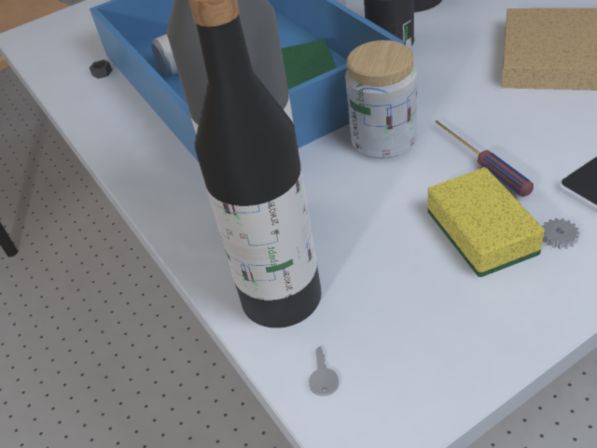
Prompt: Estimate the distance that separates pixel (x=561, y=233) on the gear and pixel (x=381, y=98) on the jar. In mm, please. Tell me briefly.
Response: I get 219 mm.

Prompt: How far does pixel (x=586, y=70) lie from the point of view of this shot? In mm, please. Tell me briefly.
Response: I'd estimate 781 mm.

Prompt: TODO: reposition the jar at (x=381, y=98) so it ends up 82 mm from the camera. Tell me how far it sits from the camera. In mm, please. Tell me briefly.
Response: Looks like 697 mm.

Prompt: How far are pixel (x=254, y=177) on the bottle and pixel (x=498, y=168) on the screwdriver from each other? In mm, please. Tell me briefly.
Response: Just about 317 mm.

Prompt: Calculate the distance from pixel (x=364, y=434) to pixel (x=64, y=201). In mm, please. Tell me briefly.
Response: Roughly 1463 mm.

